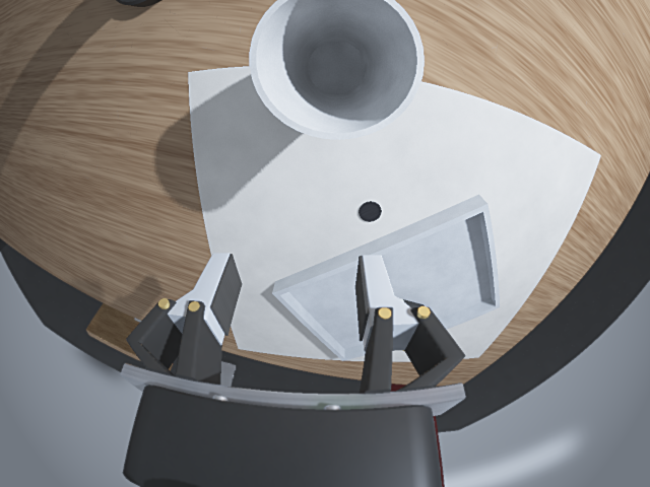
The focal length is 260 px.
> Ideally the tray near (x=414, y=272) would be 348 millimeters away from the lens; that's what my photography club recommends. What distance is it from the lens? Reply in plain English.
Around 293 millimeters.
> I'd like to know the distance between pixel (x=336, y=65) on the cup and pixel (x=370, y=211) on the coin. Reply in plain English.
roughly 138 millimeters
